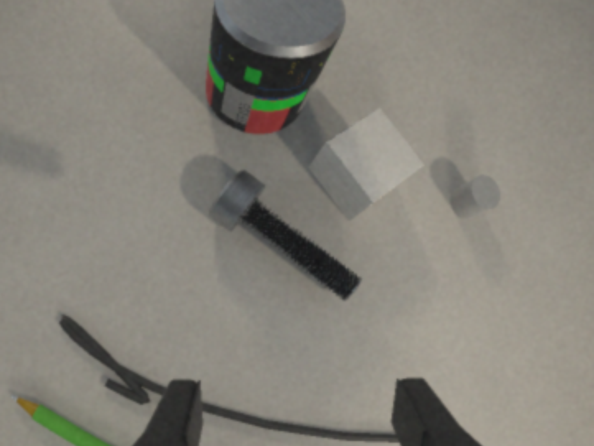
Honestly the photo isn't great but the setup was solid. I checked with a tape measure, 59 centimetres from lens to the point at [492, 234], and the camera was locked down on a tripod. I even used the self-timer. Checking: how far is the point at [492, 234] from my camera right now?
59 centimetres
